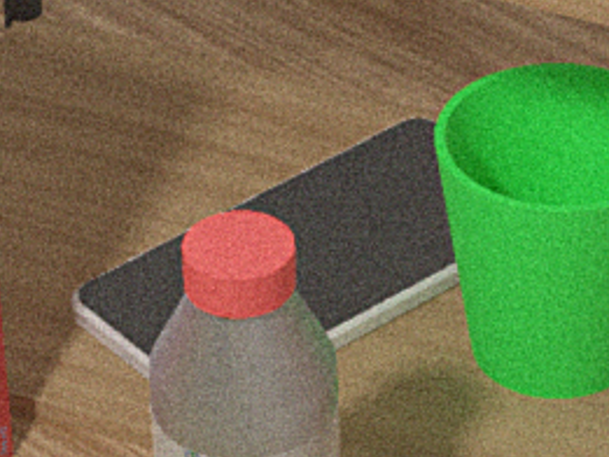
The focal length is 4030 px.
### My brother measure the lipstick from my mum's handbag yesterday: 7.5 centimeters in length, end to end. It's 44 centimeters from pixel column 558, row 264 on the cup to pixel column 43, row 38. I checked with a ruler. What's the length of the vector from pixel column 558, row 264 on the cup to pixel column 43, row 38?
44 centimeters.

